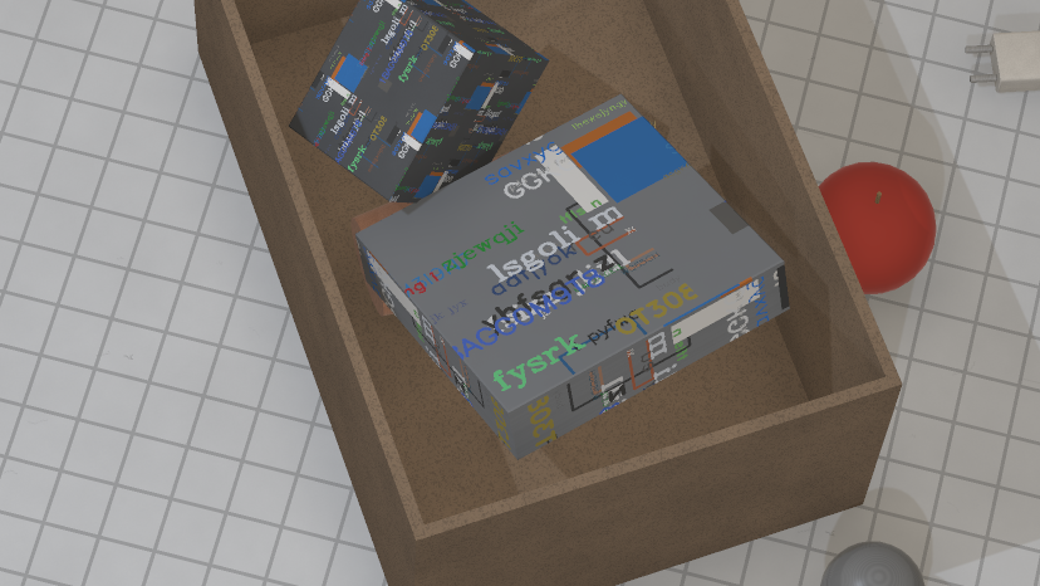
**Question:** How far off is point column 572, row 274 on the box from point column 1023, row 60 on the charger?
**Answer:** Approx. 0.36 meters

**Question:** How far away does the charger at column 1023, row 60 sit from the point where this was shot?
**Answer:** Approx. 2.18 meters

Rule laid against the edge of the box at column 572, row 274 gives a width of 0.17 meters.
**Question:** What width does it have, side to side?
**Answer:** 0.17 meters

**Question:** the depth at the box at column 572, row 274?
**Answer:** Approx. 1.93 meters

